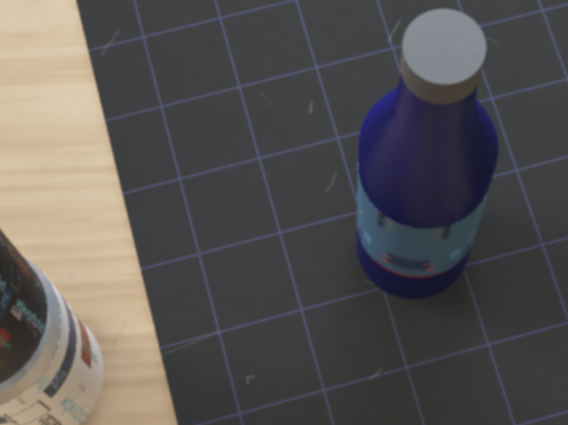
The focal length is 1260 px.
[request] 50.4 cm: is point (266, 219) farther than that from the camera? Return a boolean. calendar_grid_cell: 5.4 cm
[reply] true
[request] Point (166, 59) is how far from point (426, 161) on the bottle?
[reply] Straight line: 24.9 cm.
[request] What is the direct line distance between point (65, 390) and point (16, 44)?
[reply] Approximately 22.6 cm.
